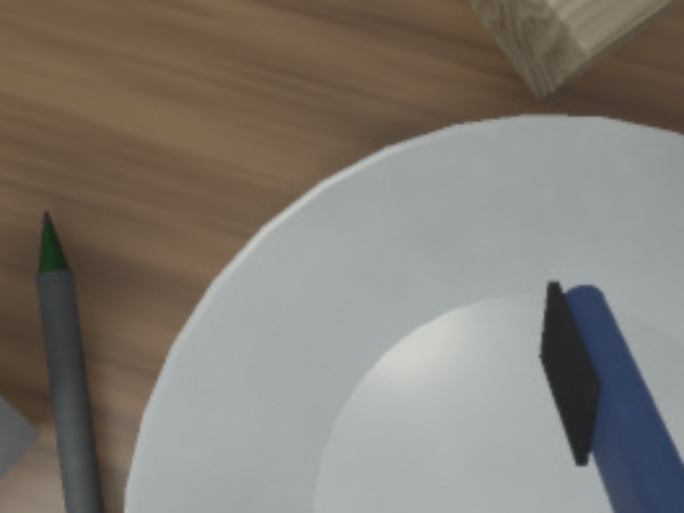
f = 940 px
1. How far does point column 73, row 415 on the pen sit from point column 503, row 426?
11.2cm
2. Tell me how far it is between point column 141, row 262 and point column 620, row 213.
12.8cm
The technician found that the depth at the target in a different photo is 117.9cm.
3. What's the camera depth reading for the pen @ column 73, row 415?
24.7cm
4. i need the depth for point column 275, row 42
25.6cm
